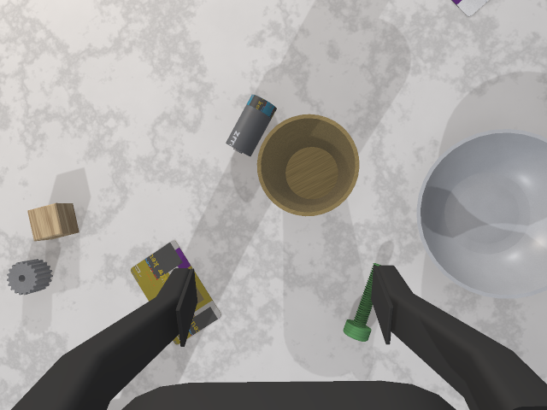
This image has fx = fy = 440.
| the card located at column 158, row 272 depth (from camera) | 42.2 centimeters |
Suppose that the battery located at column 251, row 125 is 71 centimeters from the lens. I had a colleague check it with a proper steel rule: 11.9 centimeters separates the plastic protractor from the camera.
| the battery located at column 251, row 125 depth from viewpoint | 71 centimeters |
